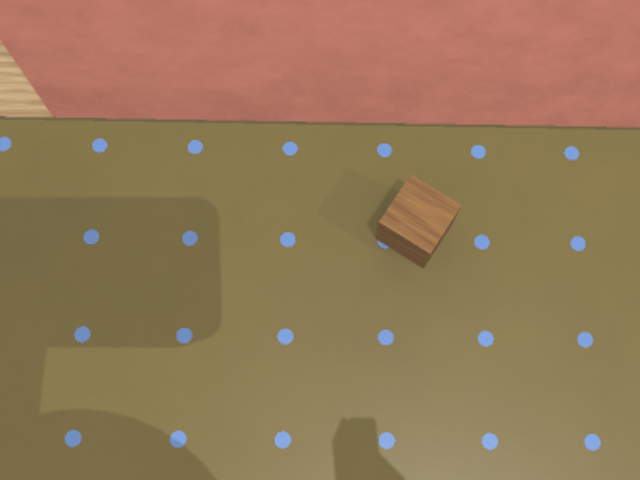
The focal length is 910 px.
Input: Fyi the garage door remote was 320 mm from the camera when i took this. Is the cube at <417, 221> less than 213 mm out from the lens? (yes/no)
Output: No
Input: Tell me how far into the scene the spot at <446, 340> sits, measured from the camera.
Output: 321 mm
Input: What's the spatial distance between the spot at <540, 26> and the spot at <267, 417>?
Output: 757 mm
